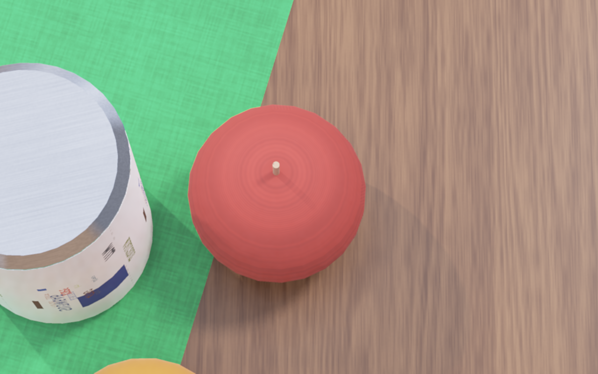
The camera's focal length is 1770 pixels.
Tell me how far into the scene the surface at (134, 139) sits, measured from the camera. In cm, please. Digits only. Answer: 72.3
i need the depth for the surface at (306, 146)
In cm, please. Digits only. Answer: 65.9
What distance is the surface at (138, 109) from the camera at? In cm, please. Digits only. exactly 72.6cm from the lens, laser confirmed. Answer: 72.6
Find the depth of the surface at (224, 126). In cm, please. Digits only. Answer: 67.4
